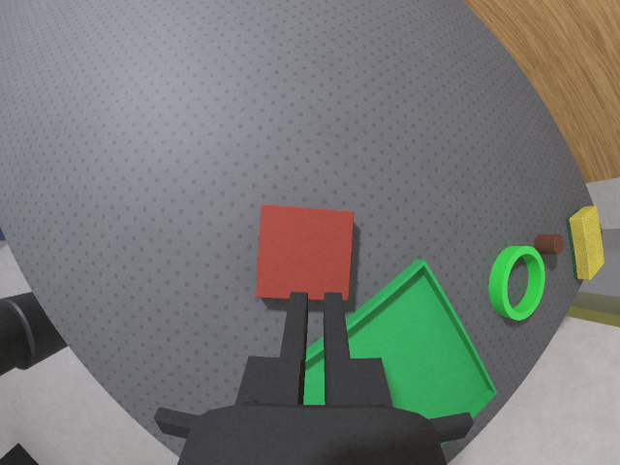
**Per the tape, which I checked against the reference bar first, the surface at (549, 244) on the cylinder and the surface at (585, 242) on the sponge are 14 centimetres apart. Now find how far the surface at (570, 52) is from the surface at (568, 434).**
about 103.5 centimetres

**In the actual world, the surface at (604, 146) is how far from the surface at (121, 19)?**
about 117.4 centimetres

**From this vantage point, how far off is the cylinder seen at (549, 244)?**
about 36.2 centimetres

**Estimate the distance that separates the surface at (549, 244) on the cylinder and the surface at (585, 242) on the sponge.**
14 centimetres

